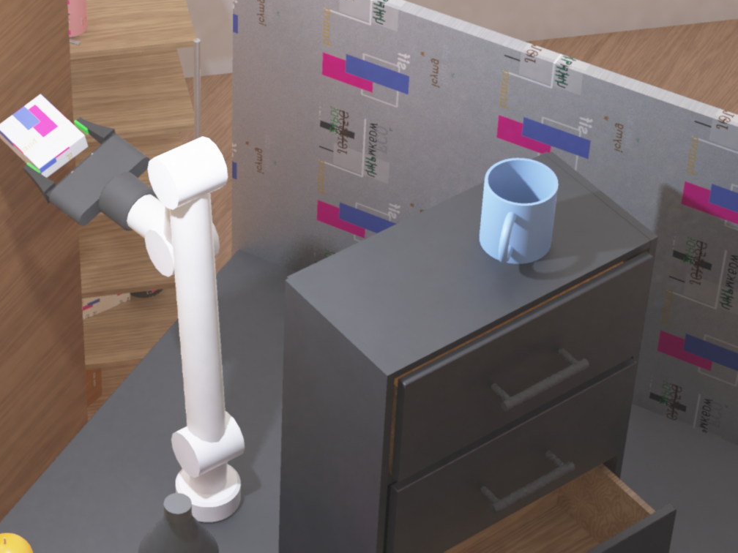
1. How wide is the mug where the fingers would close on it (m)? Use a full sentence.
The true width of the mug is 0.08 meters.
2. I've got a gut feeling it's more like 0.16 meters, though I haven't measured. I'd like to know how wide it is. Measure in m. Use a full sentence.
Edge to edge, the mug spans 0.08 meters.
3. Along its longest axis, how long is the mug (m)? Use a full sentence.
The true length of the mug, not its pixel size, is 0.11 meters.
